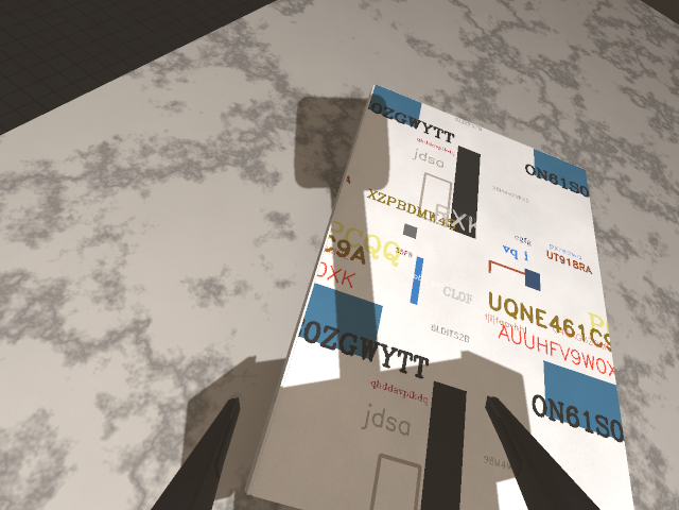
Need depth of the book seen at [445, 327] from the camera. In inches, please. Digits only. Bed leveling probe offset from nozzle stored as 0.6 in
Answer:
7.3
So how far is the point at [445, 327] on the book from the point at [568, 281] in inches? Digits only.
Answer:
3.6
